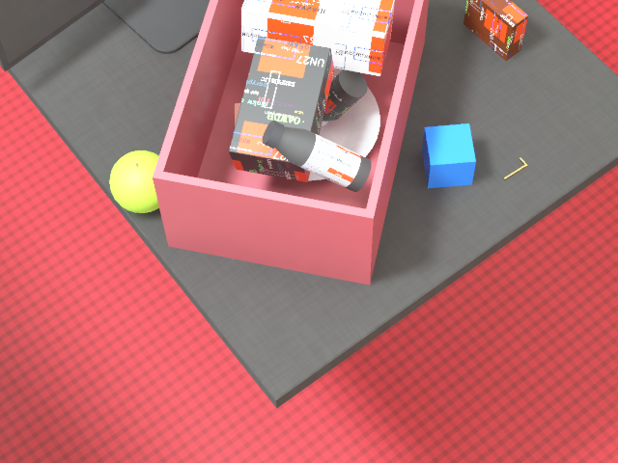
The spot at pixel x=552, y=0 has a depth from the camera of 298 centimetres.
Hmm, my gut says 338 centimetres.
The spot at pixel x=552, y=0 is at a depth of 298 centimetres.
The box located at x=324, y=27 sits 162 centimetres from the camera.
